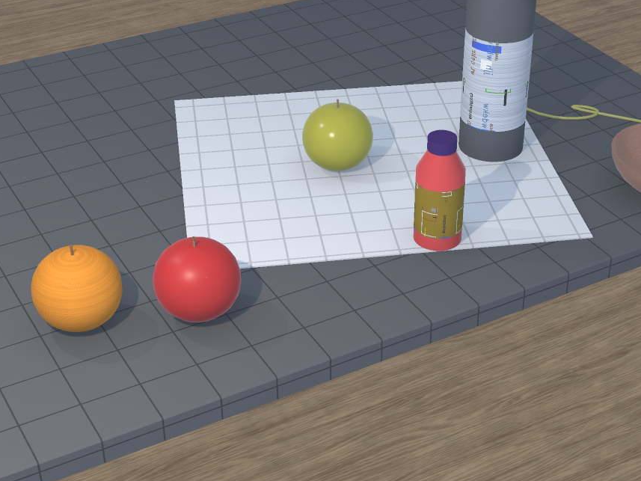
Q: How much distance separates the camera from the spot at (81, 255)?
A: 46 inches.
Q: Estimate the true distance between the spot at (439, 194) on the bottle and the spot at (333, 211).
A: 6 inches.
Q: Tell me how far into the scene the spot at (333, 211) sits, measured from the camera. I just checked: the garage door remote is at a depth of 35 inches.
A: 54 inches.
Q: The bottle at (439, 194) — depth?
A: 50 inches.
